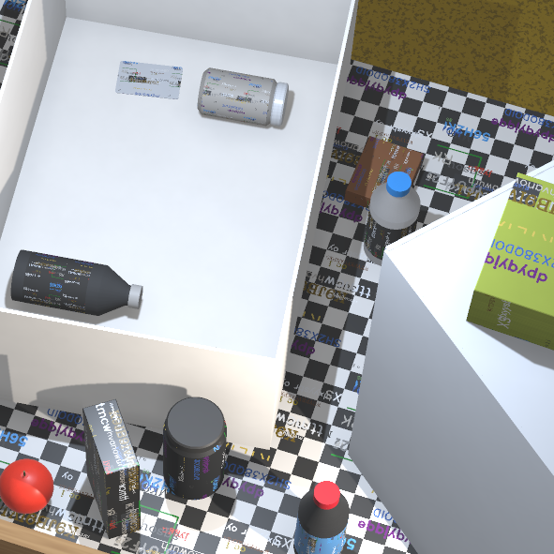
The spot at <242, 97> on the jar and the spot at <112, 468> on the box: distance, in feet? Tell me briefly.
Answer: That's roughly 2.1 ft.
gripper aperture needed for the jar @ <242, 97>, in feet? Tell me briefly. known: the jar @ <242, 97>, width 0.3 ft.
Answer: 0.3 ft
